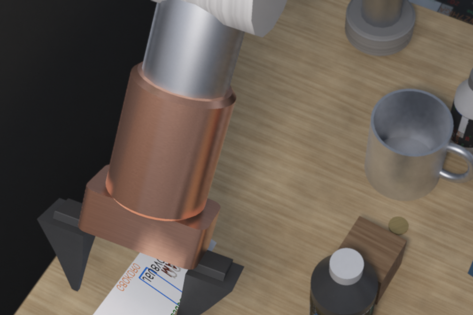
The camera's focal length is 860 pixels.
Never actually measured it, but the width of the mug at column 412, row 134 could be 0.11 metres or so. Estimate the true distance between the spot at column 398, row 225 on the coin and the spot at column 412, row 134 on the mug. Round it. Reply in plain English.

approx 0.11 metres

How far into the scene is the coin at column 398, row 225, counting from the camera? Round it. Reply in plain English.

That's 0.93 metres.

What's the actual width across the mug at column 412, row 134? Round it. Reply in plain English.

I'd estimate 0.1 metres.

